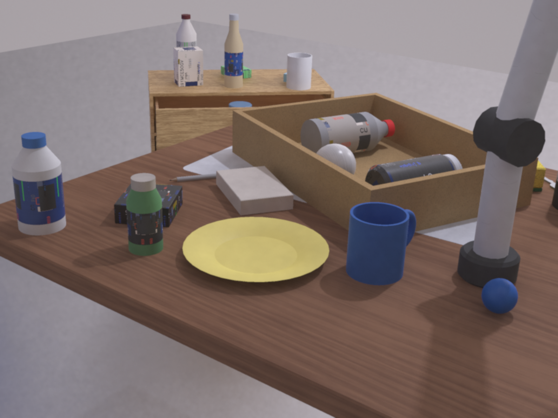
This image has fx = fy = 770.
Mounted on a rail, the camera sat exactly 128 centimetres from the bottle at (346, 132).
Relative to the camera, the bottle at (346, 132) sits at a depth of 128 centimetres.
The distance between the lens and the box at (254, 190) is 111 centimetres.
